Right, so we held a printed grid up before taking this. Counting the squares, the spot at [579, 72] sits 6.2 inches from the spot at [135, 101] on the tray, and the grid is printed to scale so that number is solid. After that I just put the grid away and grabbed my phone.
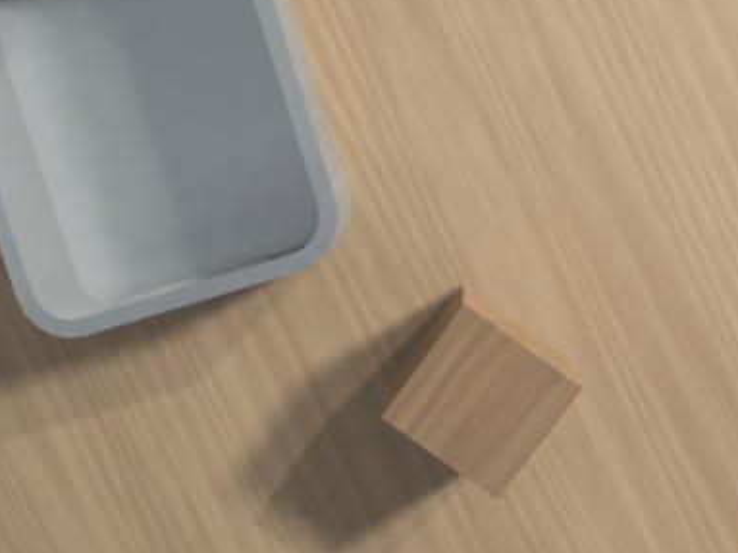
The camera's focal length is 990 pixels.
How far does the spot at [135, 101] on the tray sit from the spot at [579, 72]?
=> 6.2 inches
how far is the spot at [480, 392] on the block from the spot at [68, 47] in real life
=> 7.5 inches
